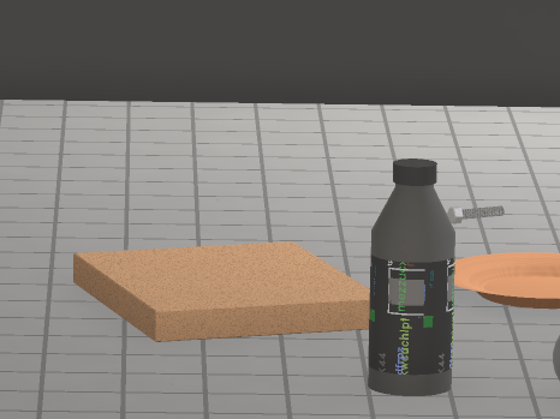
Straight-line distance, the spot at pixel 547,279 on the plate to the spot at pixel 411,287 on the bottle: 39 cm.
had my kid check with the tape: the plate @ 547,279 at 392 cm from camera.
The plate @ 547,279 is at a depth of 392 cm.
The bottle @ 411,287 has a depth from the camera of 355 cm.
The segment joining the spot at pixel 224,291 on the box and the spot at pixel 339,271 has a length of 11 cm.
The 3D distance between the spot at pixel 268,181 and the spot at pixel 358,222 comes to 17 cm.
